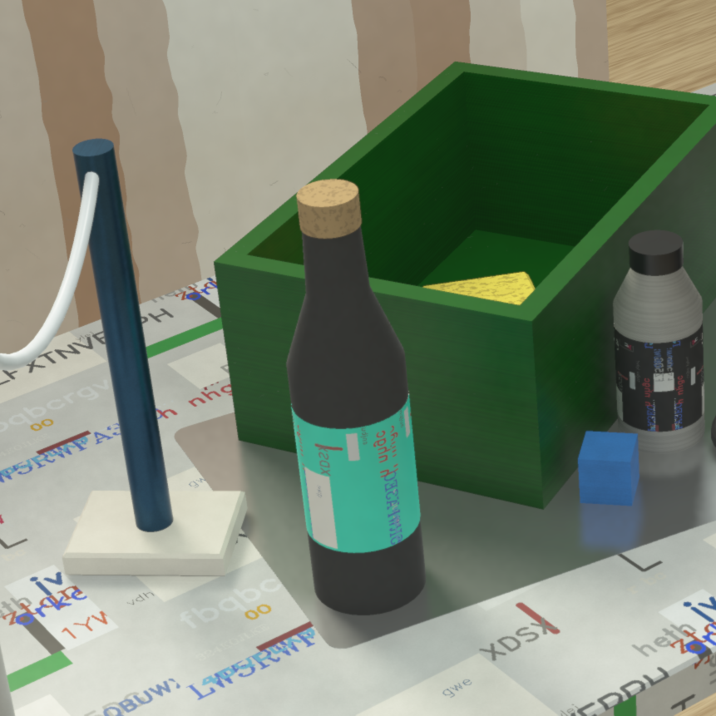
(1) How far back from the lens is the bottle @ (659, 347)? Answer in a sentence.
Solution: The bottle @ (659, 347) has a depth from the camera of 1.27 metres.
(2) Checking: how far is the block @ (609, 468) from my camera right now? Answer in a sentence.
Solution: Seen from the camera, the block @ (609, 468) lies at a depth of 1.25 metres.
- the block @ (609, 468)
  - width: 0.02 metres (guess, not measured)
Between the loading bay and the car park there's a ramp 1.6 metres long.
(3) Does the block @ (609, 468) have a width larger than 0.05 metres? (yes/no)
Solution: No
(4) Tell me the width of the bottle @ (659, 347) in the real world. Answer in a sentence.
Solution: Measured across, the bottle @ (659, 347) comes to 0.05 metres.
